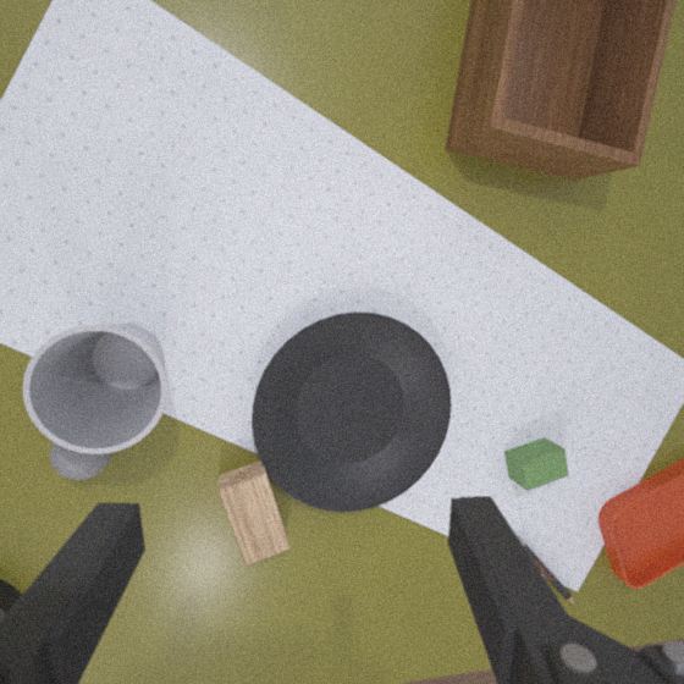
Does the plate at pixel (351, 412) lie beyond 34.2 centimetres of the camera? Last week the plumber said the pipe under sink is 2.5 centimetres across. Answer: yes
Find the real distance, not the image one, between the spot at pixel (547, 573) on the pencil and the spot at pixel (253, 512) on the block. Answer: about 29.3 centimetres
